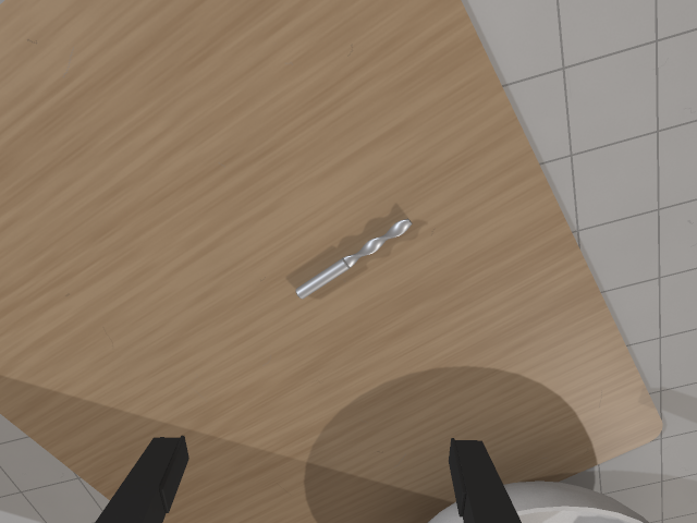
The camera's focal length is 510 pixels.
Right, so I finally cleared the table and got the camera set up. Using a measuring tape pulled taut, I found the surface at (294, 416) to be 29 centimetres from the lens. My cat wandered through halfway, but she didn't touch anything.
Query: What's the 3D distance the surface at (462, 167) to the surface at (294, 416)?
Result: 16.7 centimetres.
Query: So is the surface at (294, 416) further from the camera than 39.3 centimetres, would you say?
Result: No.
